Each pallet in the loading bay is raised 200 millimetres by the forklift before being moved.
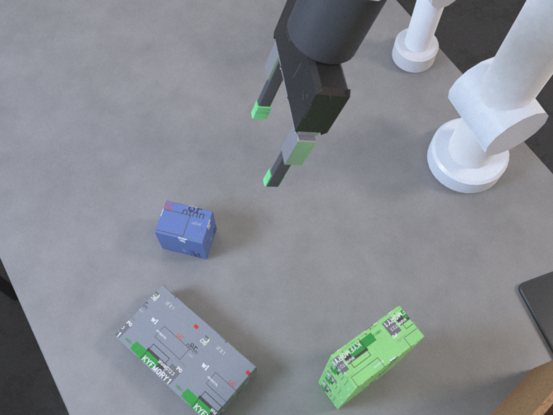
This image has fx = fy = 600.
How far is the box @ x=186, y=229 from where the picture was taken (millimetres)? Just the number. 786
